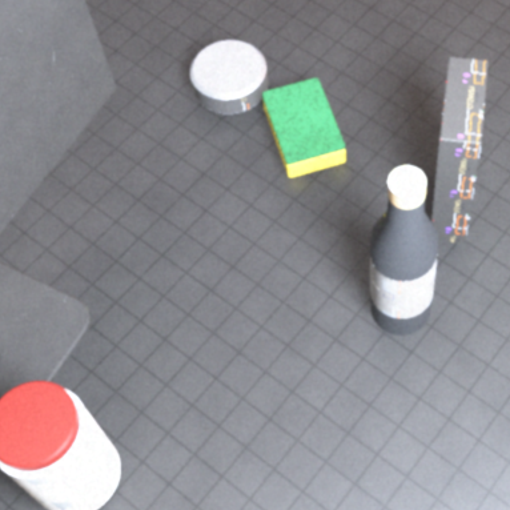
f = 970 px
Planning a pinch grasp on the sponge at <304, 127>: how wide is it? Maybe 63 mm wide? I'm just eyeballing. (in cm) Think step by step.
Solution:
Distance ≈ 104.2 cm
Edge pixels: (274, 137), (332, 116)
Span in the image = √((332 − 274)² + (137 − 116)²) = 62 px
True span = distance × span in the image / focal length = 104.2 × 62 / 970 = 6.7 cm
